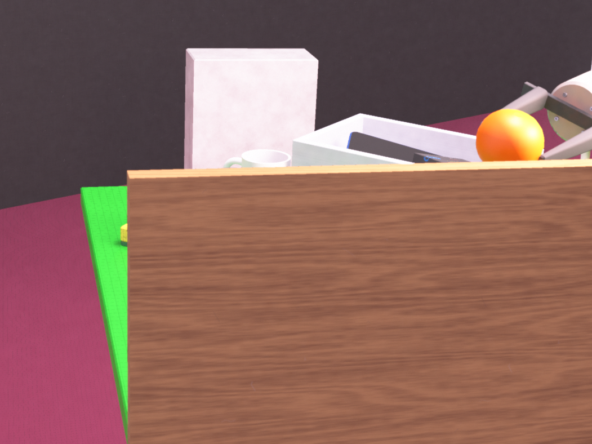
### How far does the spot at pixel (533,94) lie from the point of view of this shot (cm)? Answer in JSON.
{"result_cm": 119.7}

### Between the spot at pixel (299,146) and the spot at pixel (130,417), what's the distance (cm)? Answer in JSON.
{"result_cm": 72.3}

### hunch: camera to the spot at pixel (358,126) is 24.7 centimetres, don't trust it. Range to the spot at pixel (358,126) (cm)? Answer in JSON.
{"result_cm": 174.8}

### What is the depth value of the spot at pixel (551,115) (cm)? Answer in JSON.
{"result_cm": 122.2}

